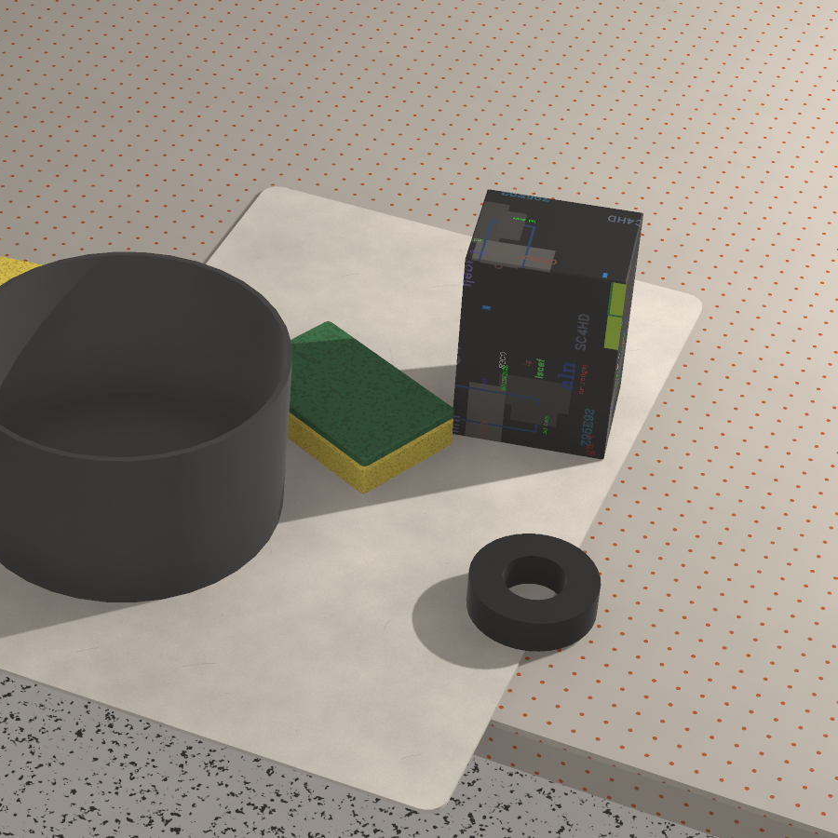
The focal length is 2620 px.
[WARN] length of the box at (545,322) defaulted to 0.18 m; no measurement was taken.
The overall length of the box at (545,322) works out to 0.13 m.
